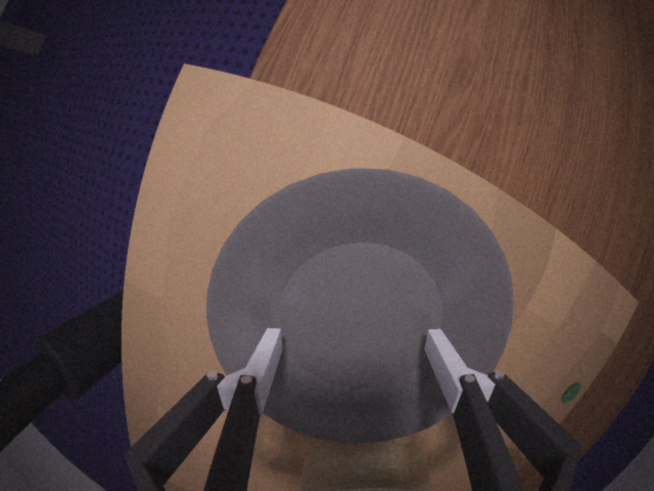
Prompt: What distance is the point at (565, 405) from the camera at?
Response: 16.2 cm

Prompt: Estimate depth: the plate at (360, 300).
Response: 15.1 cm

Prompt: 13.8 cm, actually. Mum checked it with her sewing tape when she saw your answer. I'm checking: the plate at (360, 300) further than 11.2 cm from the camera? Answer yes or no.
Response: yes

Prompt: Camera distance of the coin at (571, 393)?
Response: 14.4 cm

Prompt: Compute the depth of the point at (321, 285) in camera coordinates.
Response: 13.8 cm

